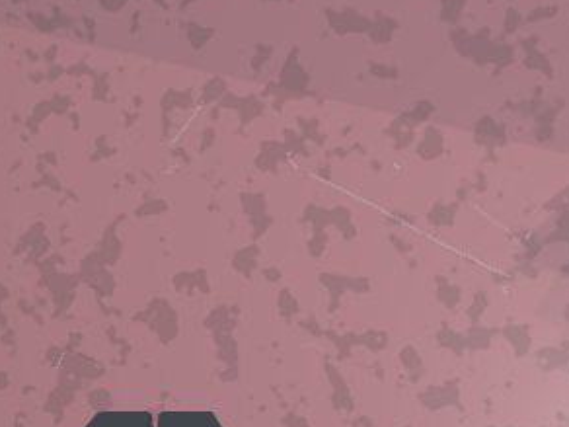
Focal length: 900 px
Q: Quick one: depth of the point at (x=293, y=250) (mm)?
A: approx. 267 millimeters
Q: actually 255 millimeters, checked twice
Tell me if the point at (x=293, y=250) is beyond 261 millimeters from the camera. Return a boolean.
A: false
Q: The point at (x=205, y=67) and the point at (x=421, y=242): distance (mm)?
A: approx. 77 millimeters
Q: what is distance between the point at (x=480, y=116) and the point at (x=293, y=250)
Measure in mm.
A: approx. 62 millimeters
